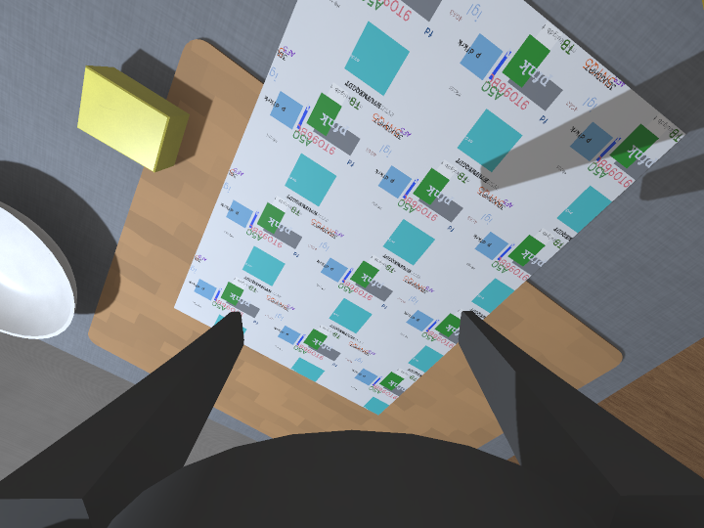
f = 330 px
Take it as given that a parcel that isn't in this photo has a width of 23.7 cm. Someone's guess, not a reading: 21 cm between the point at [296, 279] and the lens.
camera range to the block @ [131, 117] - 18.7 cm
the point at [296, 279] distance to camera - 25.1 cm
